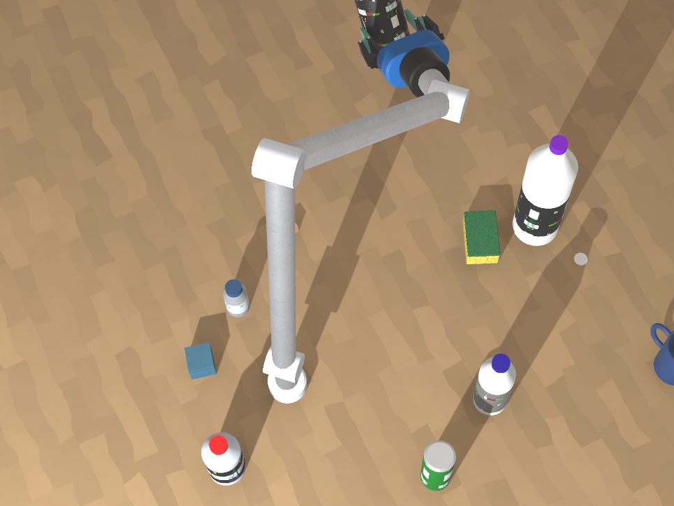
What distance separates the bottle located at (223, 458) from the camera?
2 meters.
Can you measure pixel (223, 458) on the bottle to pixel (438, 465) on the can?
0.35 meters.
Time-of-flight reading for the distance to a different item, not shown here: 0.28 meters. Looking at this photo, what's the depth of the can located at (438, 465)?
1.97 meters.
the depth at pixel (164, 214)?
2.32 meters.
